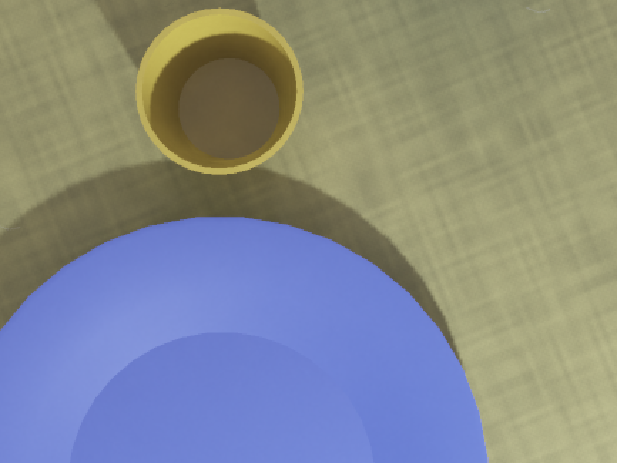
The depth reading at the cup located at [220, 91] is 2.32 meters.
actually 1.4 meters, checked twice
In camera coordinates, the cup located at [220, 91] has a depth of 1.4 meters.
